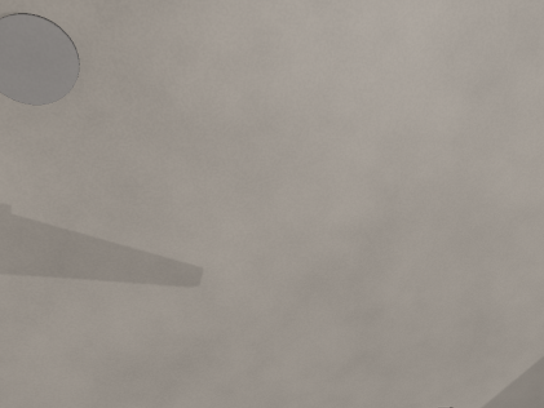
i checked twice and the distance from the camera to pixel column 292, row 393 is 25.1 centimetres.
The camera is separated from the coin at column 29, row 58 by 15.4 centimetres.
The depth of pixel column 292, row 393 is 25.1 centimetres.
